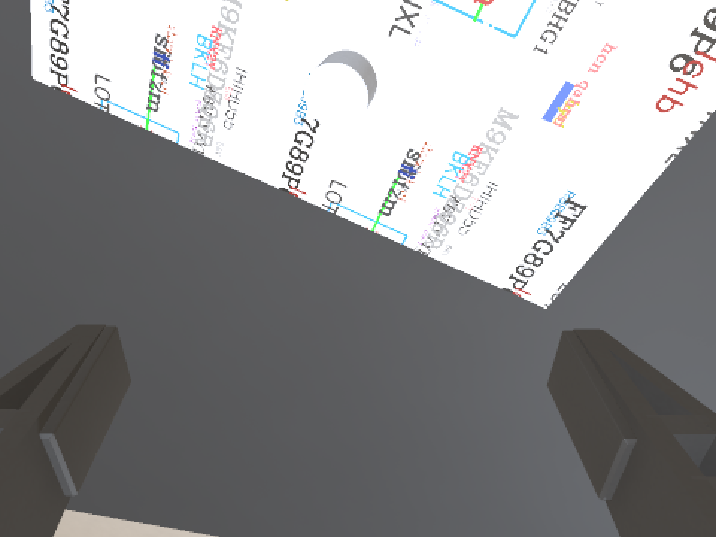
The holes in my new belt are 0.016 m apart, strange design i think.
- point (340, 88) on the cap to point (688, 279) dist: 0.17 m
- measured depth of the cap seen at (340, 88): 0.163 m
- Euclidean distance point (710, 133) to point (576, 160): 0.06 m
